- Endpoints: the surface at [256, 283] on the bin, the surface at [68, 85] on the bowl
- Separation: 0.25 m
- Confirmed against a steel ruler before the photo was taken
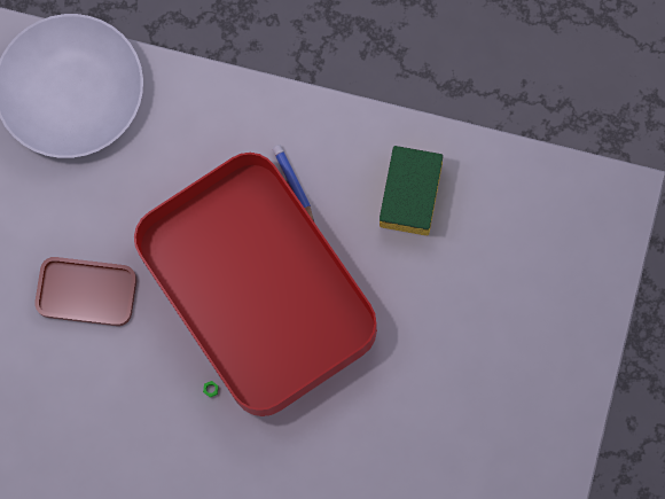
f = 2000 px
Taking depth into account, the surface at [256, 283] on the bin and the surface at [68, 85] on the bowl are 0.25 m apart.
